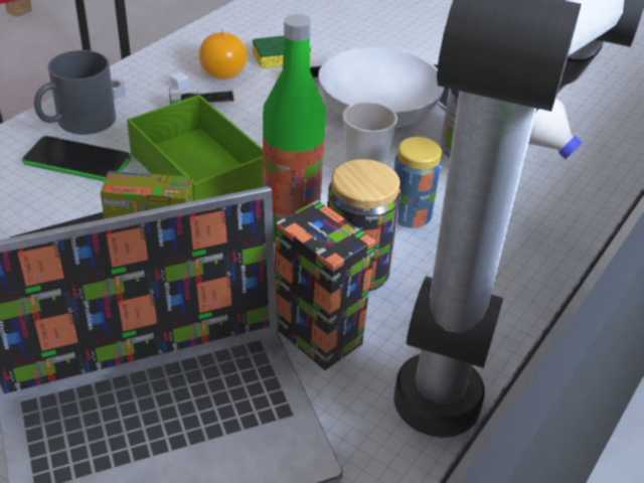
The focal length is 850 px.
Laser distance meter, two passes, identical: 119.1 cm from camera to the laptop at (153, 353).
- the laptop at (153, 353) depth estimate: 119.1 cm
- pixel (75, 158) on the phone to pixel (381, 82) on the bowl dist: 65.6 cm
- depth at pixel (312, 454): 109.7 cm
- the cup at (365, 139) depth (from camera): 148.7 cm
